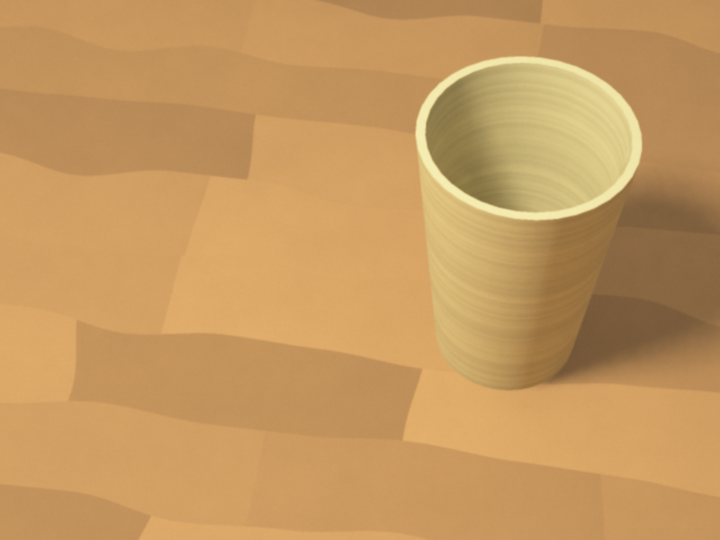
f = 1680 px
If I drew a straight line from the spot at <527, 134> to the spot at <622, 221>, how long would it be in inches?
3.7 inches
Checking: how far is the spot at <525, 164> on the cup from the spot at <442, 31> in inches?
6.1 inches
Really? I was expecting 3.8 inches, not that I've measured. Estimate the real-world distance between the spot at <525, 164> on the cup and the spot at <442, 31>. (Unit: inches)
6.1 inches
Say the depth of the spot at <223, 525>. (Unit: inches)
22.8 inches
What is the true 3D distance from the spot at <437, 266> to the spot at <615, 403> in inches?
3.5 inches
